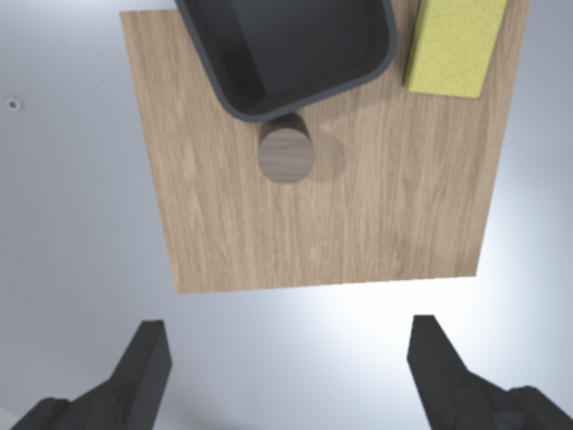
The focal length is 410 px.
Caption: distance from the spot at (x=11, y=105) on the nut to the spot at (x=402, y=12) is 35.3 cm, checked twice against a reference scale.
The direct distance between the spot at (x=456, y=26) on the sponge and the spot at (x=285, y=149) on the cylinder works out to 17.1 cm.
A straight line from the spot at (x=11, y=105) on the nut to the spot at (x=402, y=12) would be 35.3 cm long.
